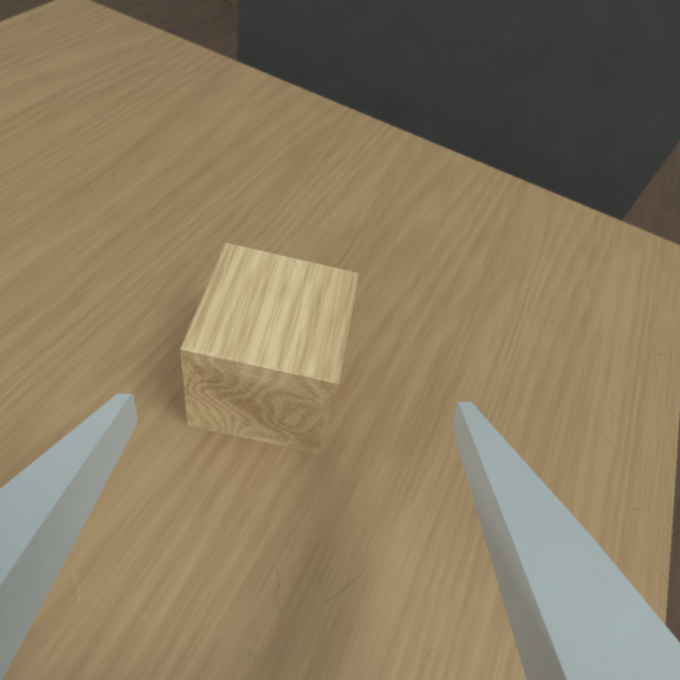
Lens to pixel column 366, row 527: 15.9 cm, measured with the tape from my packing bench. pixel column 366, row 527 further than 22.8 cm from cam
no
